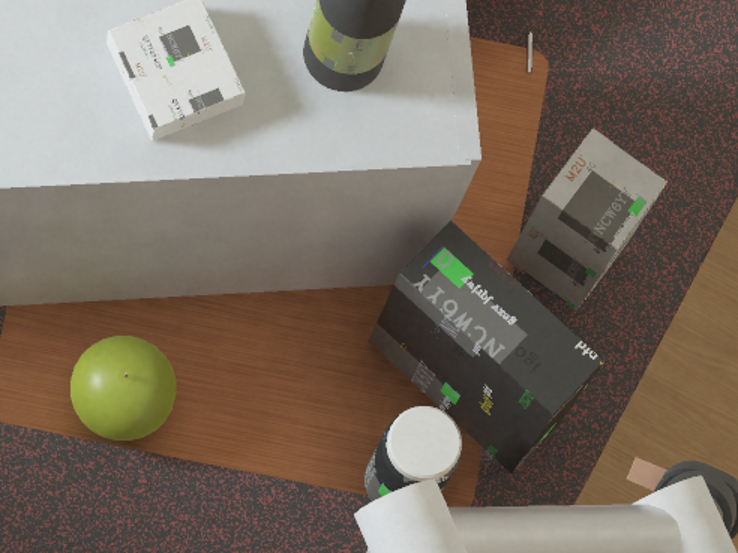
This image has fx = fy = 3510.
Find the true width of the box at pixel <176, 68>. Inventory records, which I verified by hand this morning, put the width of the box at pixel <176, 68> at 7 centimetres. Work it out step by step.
Physical span = 7.0 cm (from the question)
Answer: 7.0 cm
